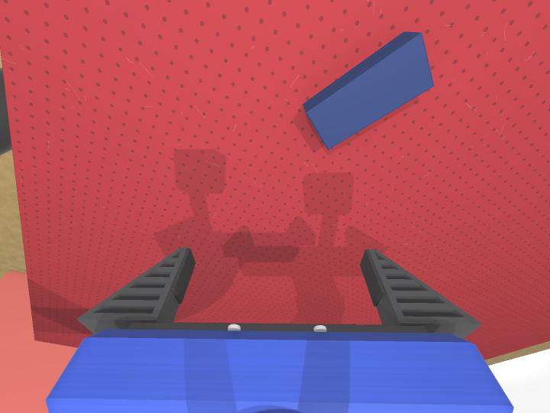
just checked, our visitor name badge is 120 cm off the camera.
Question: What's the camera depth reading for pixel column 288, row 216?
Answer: Approx. 25 cm

